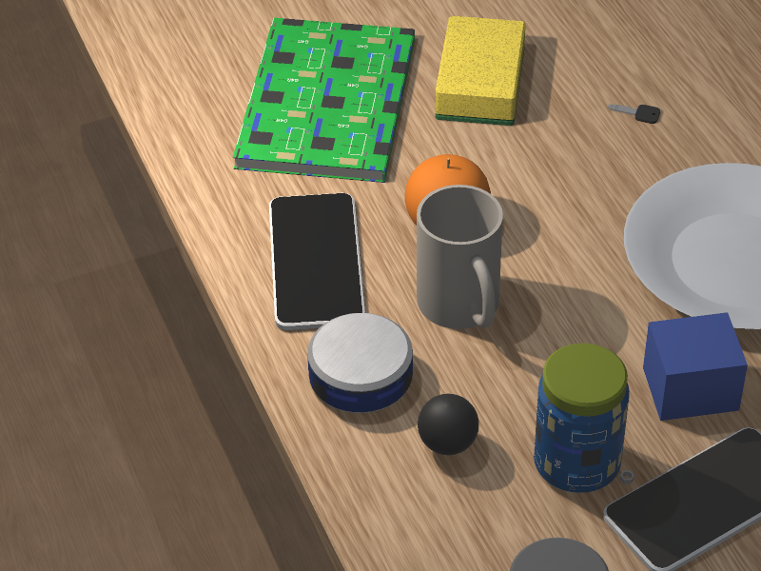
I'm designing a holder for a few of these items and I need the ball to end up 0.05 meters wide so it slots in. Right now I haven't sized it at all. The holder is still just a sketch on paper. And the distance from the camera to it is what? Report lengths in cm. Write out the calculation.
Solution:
Real size ≈ 4.7 cm
Edge pixels: (418, 424), (478, 424)
Size in the image = 478 - 418 = 60 px
Focal length ≈ 1970 px
Depth = focal length · real size / size in the image = 1970 · 4.7 / 60 = 154.3 cm
